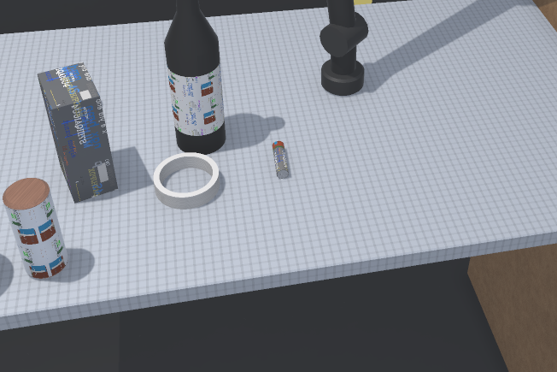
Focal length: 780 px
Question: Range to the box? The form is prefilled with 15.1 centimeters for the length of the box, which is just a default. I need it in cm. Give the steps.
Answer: True span ≈ 19.1 cm
Endpoints: (63, 67), (96, 196)
Span in the image = √((96 − 63)² + (196 − 67)²) = 133 px
Depth = focal length × true span ÷ span in the image = 780 × 19.1 ÷ 133 = 112.0 cm
